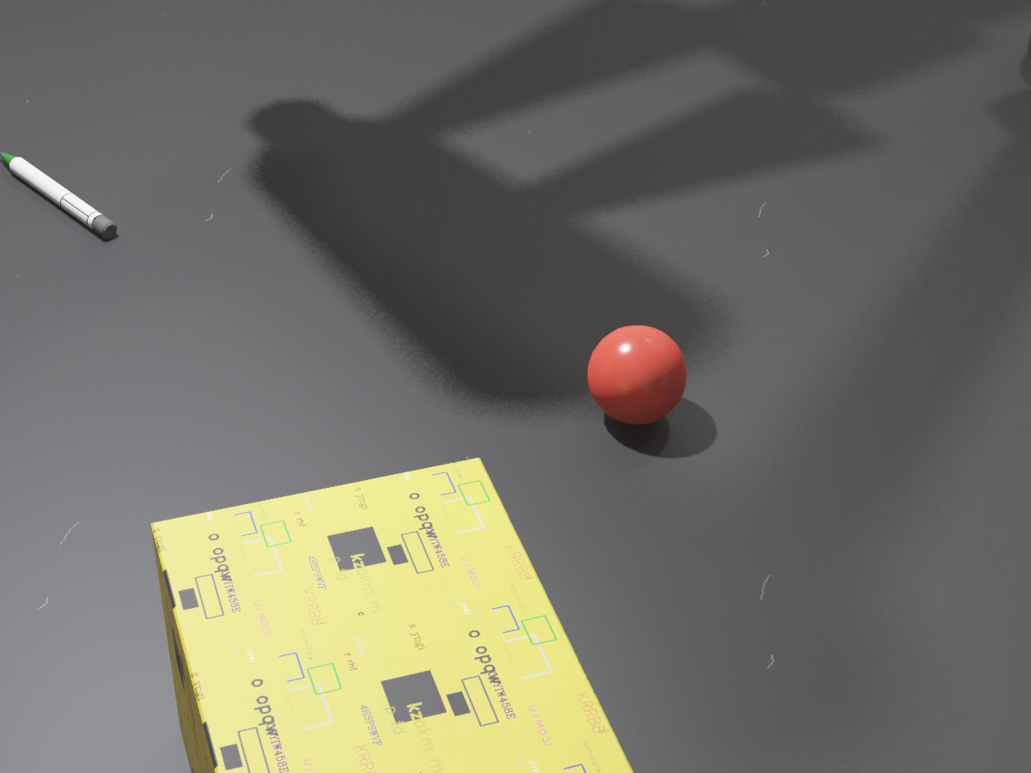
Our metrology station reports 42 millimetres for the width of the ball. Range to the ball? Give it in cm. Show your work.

True size ≈ 4.2 cm (from the question)
Edge pixels: (588, 374), (686, 374)
Size in the image = 686 - 588 = 98 px
Focal length ≈ 1870 px
Depth = focal length * true size / size in the image = 1870 * 4.2 / 98 = 80.1 cm
